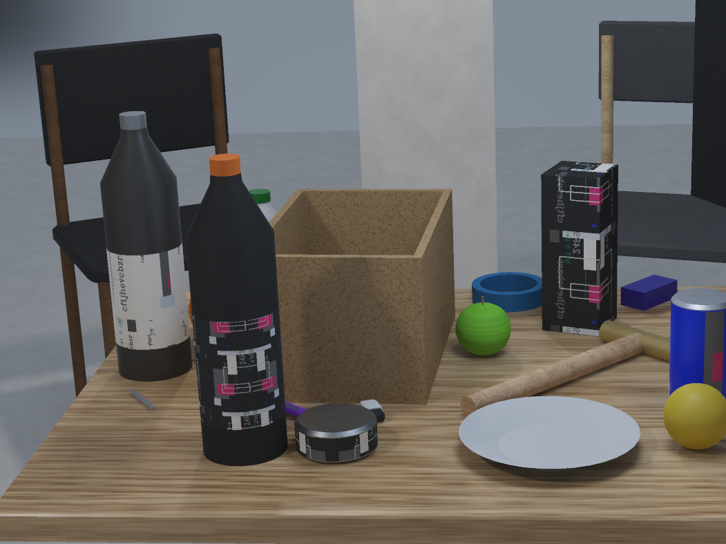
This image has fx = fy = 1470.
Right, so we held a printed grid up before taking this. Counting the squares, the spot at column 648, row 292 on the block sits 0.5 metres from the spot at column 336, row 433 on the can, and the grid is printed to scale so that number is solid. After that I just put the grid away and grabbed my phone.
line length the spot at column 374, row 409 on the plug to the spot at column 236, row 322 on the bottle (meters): 0.2
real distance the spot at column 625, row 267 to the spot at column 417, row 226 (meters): 2.2
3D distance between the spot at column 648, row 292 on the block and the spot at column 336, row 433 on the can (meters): 0.5
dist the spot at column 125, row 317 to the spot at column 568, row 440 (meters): 0.5
